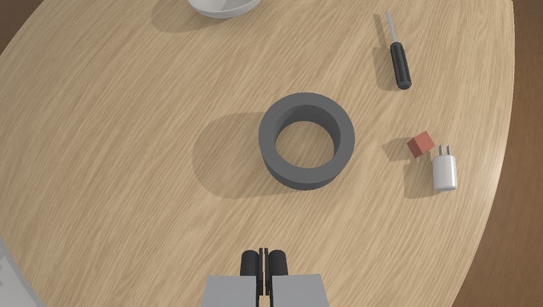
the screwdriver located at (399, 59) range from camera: 0.356 metres
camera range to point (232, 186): 0.338 metres
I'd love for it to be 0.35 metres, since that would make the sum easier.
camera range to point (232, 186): 0.338 metres
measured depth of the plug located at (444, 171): 0.296 metres
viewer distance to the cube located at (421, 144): 0.315 metres
